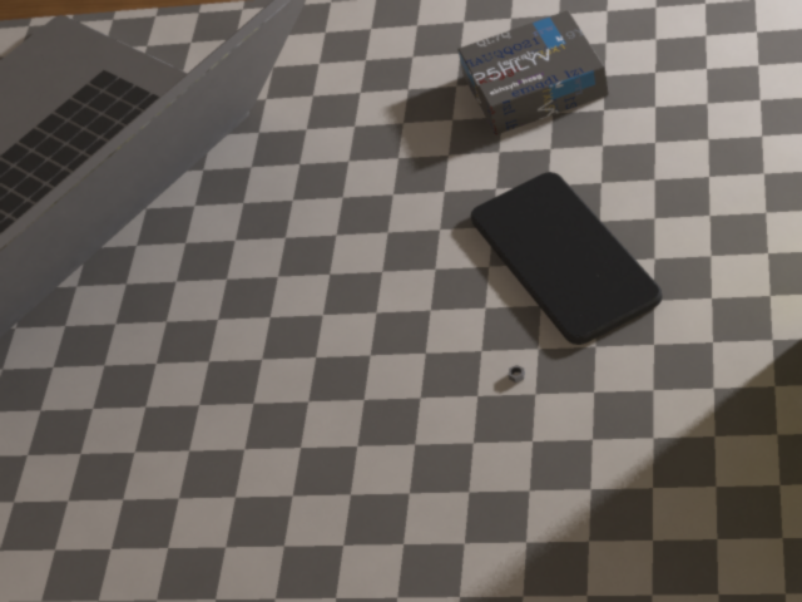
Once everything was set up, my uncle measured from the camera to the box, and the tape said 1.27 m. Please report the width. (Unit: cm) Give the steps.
Distance from the camera = 127.0 cm (as stated)
Opposite edges: (473, 93), (592, 50)
Size in the image = sqrt((592 - 473)^2 + (93 - 50)^2) = 127 px
Focal length ≈ 1760 px
True size = distance from the camera * size in the image / focal length = 127.0 * 127 / 1760 = 9.2 cm
